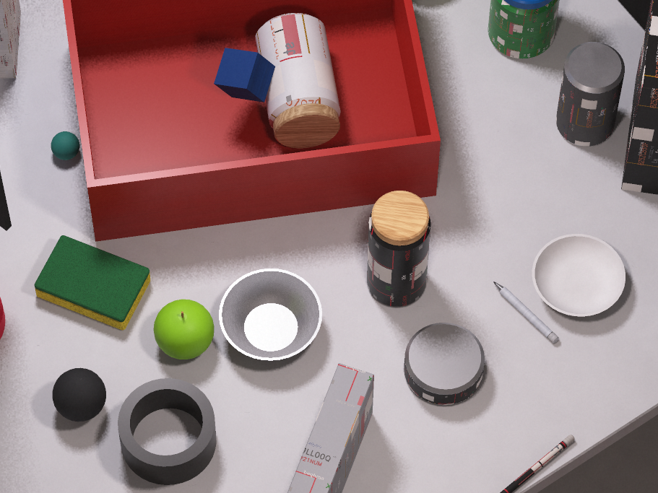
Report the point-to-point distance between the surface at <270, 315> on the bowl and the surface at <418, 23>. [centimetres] 41 centimetres
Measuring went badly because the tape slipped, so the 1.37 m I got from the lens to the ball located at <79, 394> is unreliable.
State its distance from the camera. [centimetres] 278 centimetres
